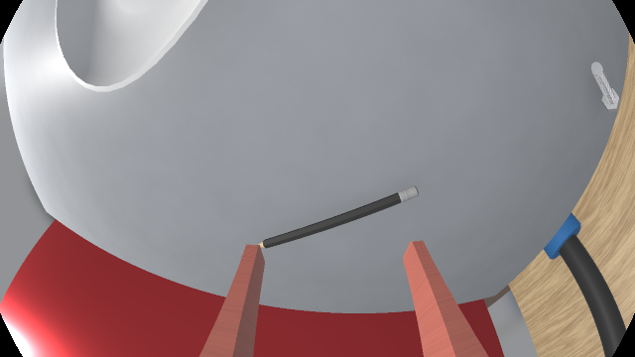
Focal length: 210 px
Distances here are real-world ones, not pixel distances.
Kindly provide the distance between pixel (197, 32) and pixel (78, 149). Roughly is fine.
0.18 meters
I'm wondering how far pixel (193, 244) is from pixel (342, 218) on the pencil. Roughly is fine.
0.14 meters
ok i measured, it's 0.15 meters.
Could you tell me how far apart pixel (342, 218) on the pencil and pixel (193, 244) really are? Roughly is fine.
0.15 meters
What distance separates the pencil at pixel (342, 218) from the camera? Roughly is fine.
0.15 meters
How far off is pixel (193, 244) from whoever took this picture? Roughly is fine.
0.18 meters
